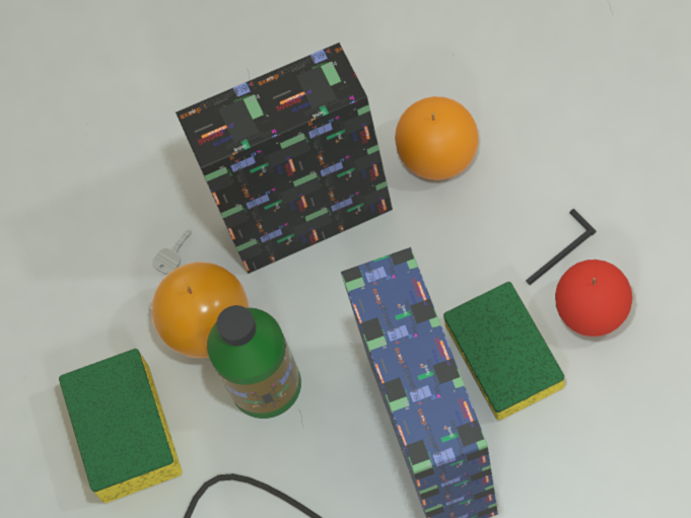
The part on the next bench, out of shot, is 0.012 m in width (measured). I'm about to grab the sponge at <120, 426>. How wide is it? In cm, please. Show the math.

Depth ≈ 139.8 cm
Edge pixels: (76, 439), (163, 412)
Apparent size = √((163 - 76)² + (439 - 412)²) = 91 px
Focal length ≈ 1650 px
Physical size = depth × apparent size / focal length = 139.8 × 91 / 1650 = 7.7 cm
